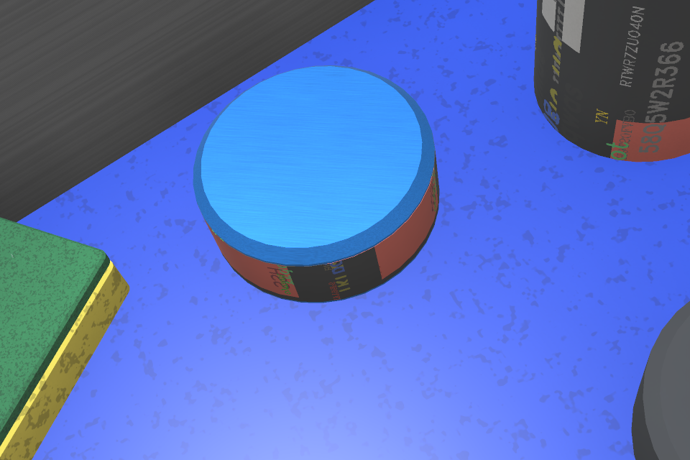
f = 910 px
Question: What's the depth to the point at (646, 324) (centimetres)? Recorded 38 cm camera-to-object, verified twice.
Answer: 38 cm

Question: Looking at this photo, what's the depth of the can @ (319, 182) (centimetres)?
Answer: 39 cm

